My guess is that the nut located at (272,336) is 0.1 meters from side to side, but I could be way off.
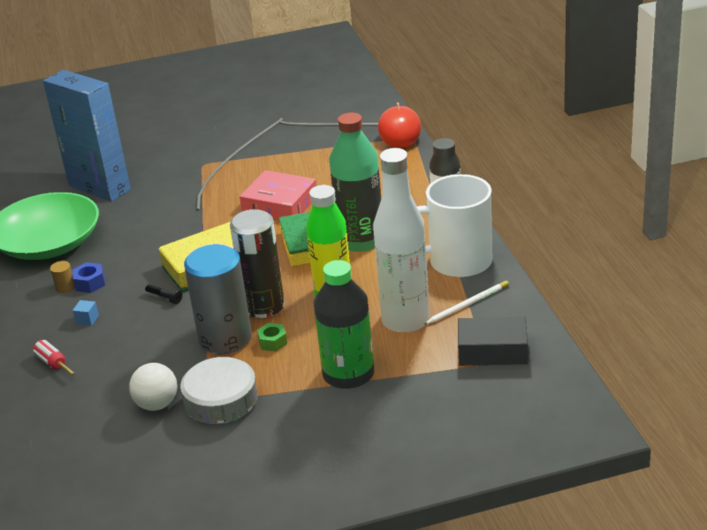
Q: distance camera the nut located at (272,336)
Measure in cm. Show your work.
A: Actual span ≈ 3.2 cm
Opposite edges: (259, 339), (285, 335)
Span in pixels = √((285 − 259)² + (339 − 335)²) = 26 px
Focal length ≈ 1250 px
Distance from the camera = focal length × actual span / span in pixels = 1250 × 3.2 / 26 = 153.8 cm
